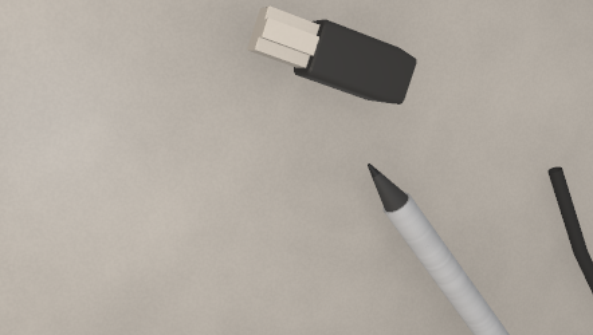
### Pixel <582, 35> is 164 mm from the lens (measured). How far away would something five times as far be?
Going by the figure you gave, it's 820 mm.

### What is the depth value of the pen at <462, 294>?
The depth is 154 mm.

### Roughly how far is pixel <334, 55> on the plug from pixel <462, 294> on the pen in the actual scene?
Straight line: 60 mm.

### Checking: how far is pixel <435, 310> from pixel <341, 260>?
Straight line: 27 mm.

